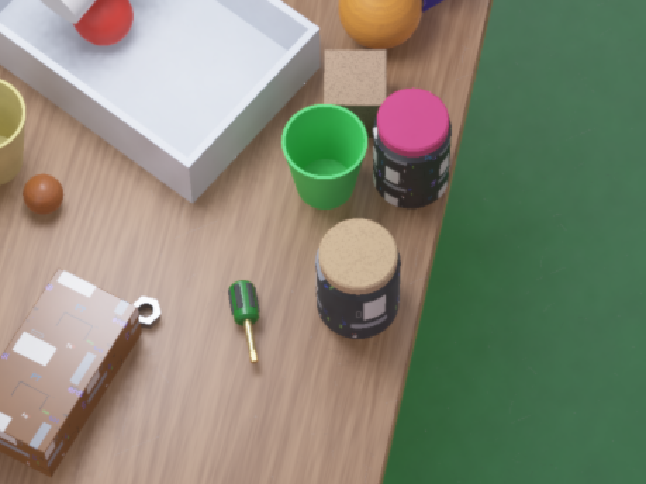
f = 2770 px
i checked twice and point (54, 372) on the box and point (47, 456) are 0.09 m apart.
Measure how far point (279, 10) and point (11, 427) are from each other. 0.56 m
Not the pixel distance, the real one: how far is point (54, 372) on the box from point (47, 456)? 0.09 m
